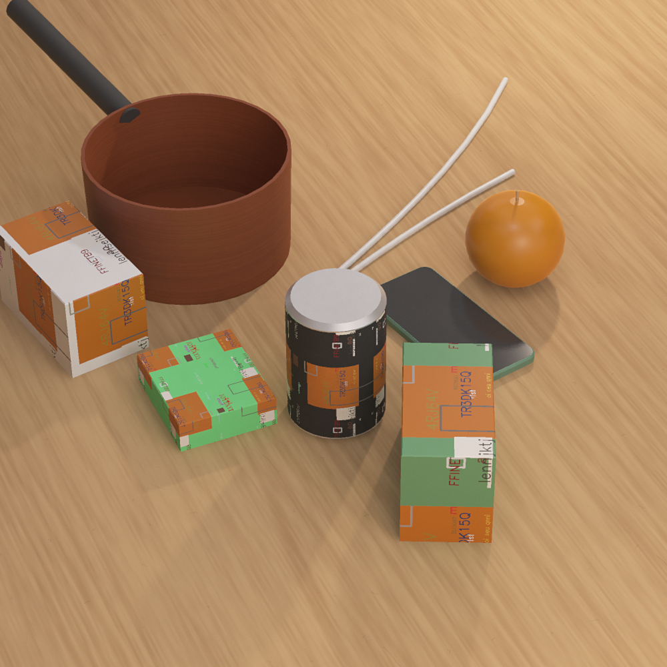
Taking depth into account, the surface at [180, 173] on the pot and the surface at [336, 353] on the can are 0.36 meters apart.
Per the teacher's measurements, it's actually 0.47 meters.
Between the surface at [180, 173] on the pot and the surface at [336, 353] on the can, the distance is 0.47 meters.
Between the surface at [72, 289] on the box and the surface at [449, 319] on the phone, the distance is 0.39 meters.
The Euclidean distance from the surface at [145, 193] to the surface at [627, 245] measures 0.53 meters.
